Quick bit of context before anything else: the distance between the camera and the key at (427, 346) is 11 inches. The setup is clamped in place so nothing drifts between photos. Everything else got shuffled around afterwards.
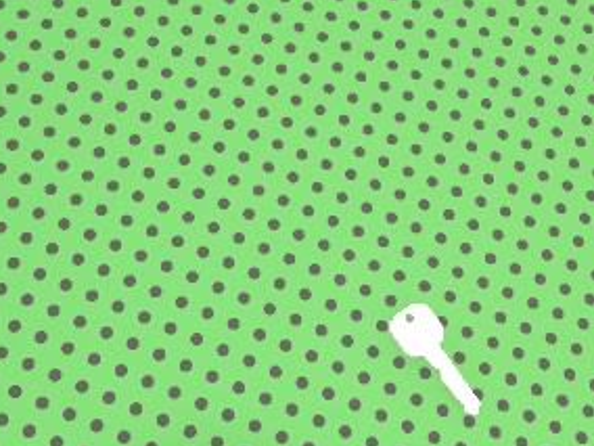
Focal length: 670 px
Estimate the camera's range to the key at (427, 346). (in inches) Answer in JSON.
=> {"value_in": 11}
